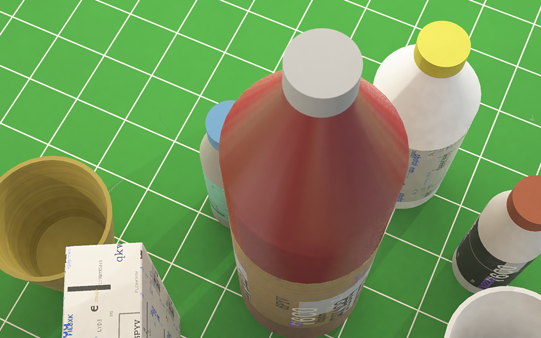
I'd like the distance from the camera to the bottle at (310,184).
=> around 33.9 centimeters
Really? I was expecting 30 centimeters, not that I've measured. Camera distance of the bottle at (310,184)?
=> around 33.9 centimeters
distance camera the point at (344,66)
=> around 30.3 centimeters
